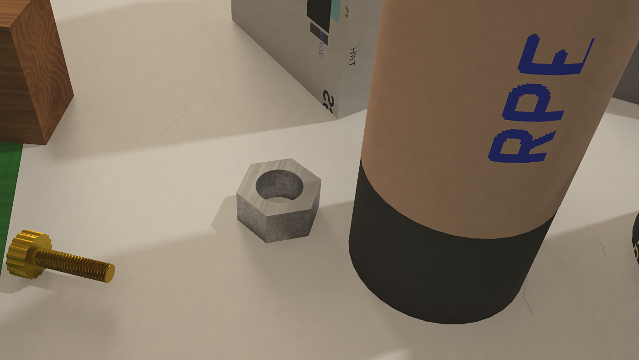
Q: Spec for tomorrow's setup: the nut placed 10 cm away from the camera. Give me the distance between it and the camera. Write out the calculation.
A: Actual span ≈ 2.8 cm
Opposite edges: (237, 206), (319, 194)
Apparent span = √((319 − 237)² + (206 − 194)²) = 83 px
Focal length ≈ 620 px
Depth = focal length × actual span / apparent span = 620 × 2.8 / 83 = 20.9 cm
